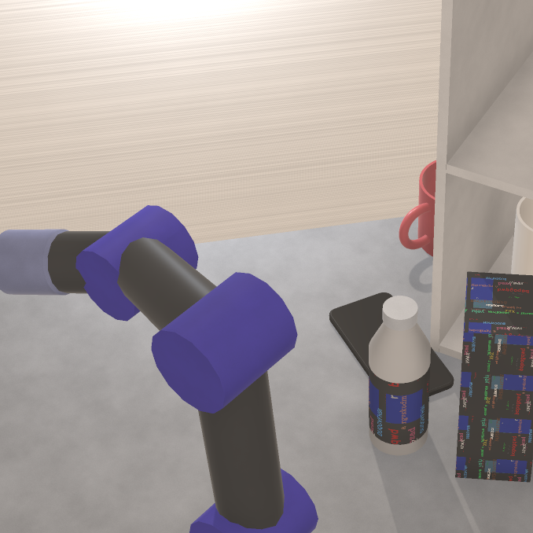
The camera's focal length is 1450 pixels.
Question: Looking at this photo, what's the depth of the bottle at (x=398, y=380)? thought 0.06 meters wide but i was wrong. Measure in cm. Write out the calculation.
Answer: Real span: about 5.3 cm
Edge pixels: (369, 375), (429, 375)
Apparent span = 429 - 369 = 60 px
Depth = focal length * real span / apparent span = 1450 * 5.3 / 60 = 128.1 cm
